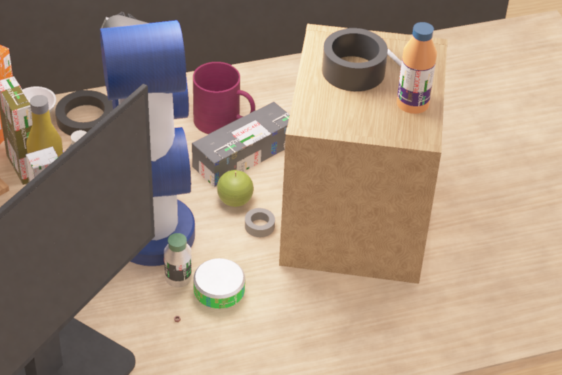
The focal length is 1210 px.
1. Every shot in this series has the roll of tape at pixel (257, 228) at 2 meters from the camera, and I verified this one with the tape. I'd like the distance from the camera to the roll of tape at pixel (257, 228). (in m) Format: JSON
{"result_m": 2}
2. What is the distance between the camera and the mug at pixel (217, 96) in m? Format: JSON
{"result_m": 2.13}
